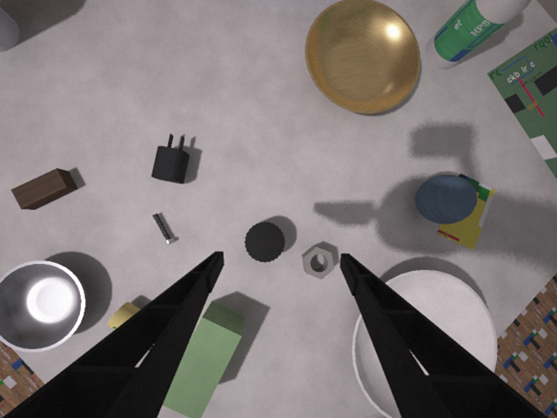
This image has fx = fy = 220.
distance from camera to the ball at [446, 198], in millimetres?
231 mm
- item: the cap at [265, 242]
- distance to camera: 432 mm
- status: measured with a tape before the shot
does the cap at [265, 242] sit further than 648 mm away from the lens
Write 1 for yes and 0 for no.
0
